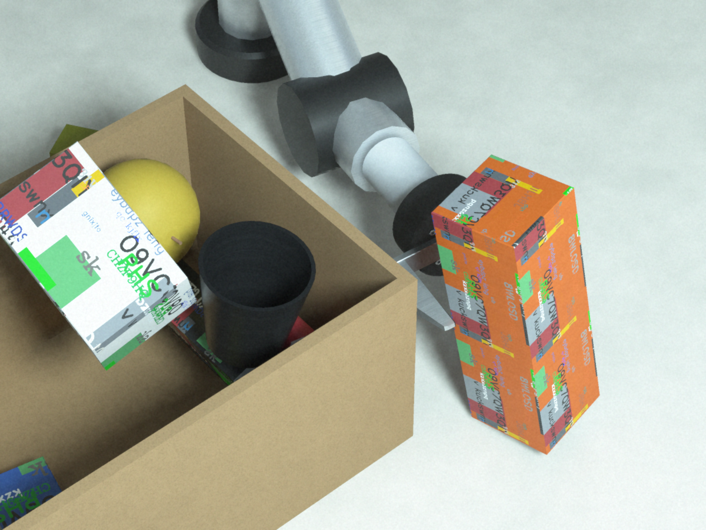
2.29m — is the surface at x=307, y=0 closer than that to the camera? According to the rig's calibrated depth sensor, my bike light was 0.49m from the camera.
yes
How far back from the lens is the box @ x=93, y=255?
1.21m
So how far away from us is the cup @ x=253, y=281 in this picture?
1.29m
